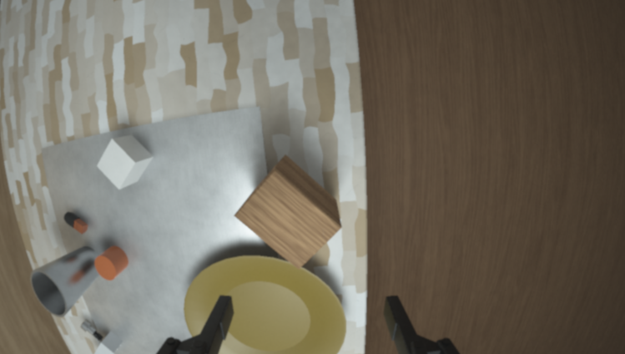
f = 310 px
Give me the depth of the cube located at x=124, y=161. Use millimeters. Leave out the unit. 268
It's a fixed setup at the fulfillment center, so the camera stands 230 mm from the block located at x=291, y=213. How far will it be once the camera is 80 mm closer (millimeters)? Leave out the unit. 150
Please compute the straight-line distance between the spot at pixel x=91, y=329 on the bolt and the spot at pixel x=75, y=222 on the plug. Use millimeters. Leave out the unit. 190
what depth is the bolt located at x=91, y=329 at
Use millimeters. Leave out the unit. 349
